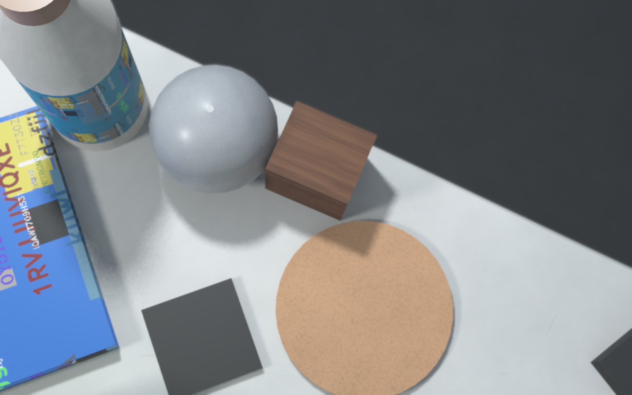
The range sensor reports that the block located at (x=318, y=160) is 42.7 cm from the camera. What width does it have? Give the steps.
Distance = 42.7 cm (given)
Opposite edges: (277, 143), (358, 178)
Size in pixels = sqrt((358 - 277)^2 + (178 - 143)^2) = 88 px
Focal length ≈ 840 px
Actual size = distance * size in pixels / focal length = 42.7 * 88 / 840 = 4.5 cm
